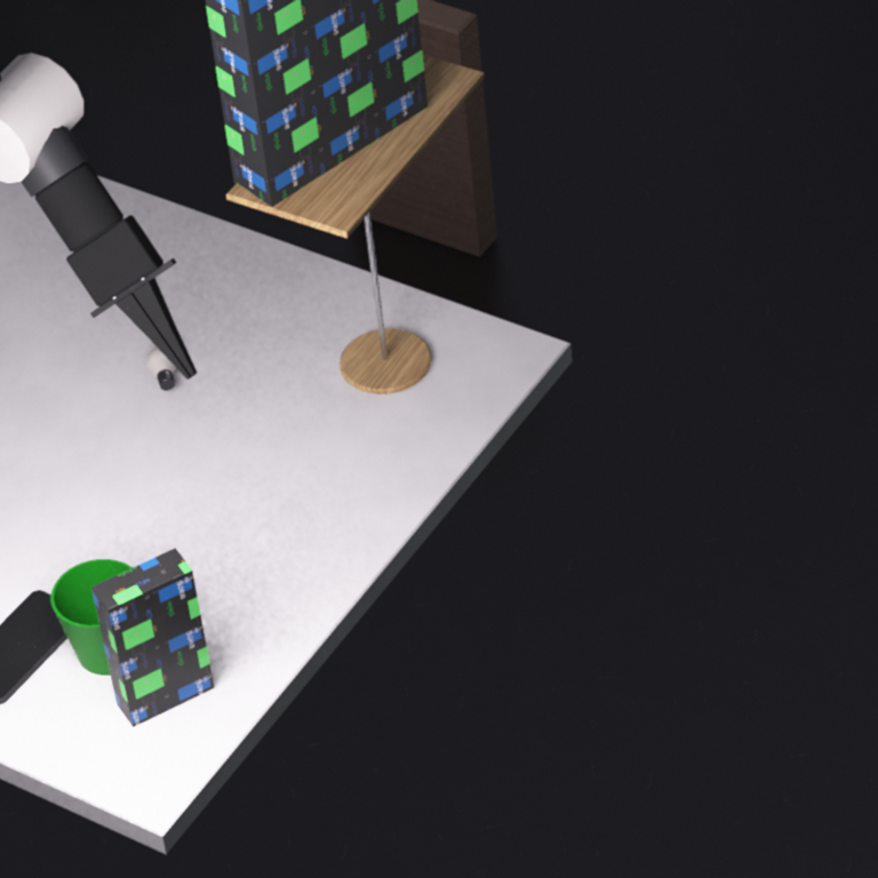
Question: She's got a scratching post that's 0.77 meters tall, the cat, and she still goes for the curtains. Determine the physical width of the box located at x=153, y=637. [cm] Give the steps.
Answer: Distance ≈ 340.6 cm
Endpoints: (105, 648), (202, 626)
Size in the image = √((202 - 105)² + (648 - 626)²) = 99 px
Focal length ≈ 3580 px
Real size = distance × size in the image / focal length = 340.6 × 99 / 3580 = 9.4 cm
